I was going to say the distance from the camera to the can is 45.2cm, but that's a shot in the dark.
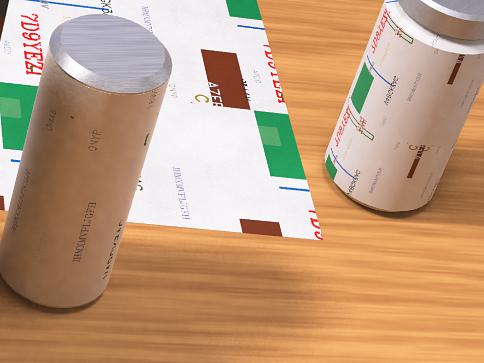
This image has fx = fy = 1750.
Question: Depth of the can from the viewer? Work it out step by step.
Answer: True size: about 5.2 cm
Endpoints: (24, 147), (140, 175)
Size in the image = sqrt((140 - 24)^2 + (175 - 147)^2) = 119 px
Depth = focal length * true size / size in the image = 1750 * 5.2 / 119 = 76.5 cm
